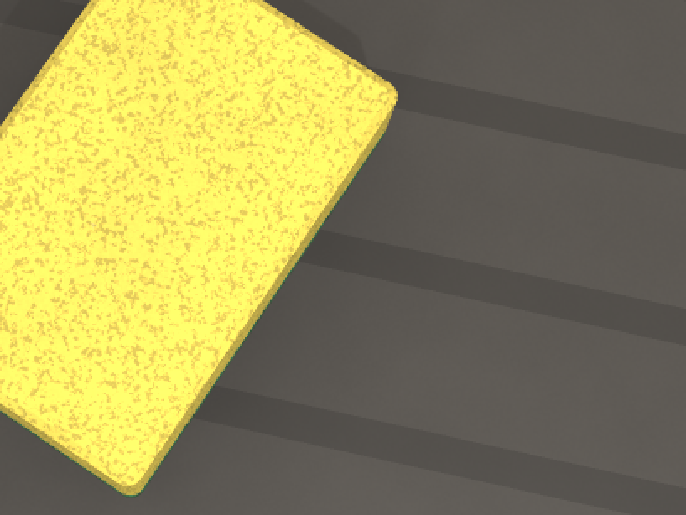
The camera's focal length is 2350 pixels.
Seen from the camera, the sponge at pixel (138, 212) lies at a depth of 19.9 inches.
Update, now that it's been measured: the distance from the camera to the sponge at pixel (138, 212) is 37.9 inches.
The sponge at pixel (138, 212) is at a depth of 37.9 inches.
